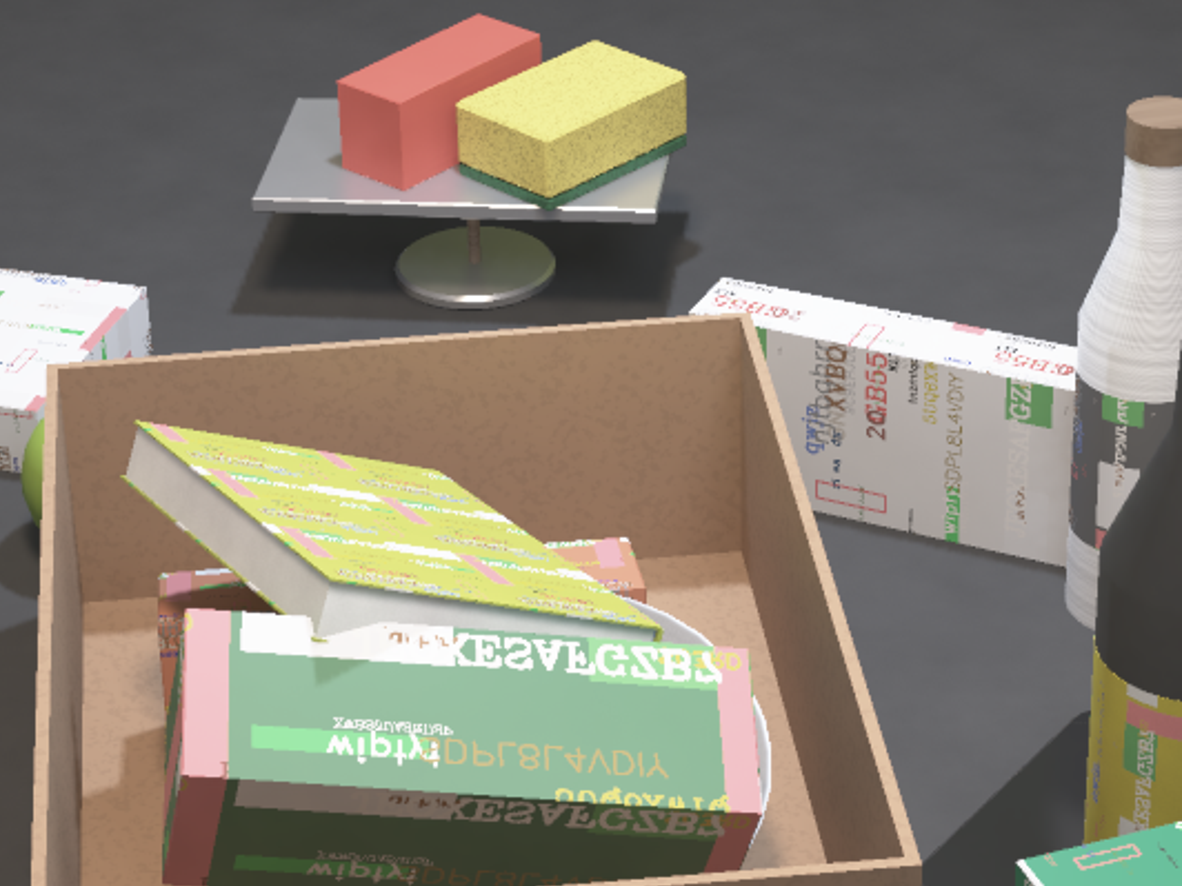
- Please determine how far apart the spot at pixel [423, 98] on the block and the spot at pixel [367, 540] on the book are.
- 0.48 m
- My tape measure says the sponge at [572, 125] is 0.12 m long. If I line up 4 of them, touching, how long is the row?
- 0.48 m
